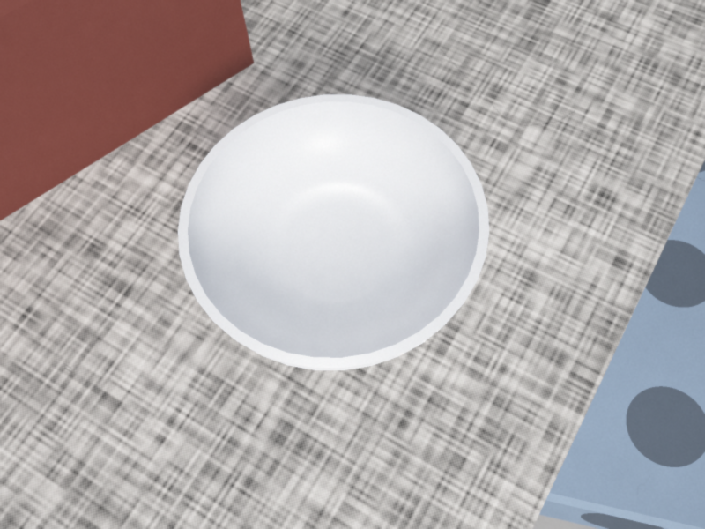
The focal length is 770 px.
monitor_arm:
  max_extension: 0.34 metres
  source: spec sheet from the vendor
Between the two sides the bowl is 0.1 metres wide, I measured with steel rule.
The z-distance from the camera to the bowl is 0.27 metres.
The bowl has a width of 0.1 metres.
